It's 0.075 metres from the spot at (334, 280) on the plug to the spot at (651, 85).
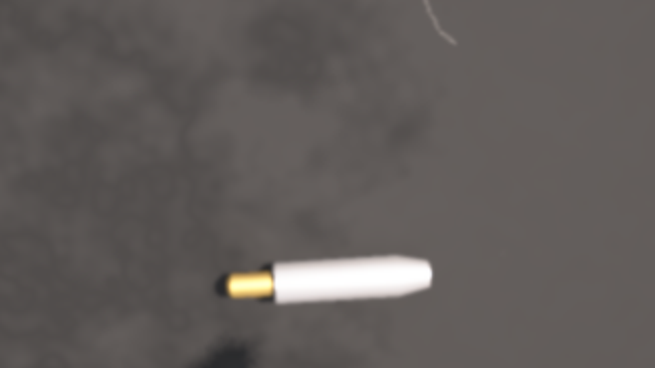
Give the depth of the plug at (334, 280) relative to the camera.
0.175 metres
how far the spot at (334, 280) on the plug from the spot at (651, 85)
0.075 metres
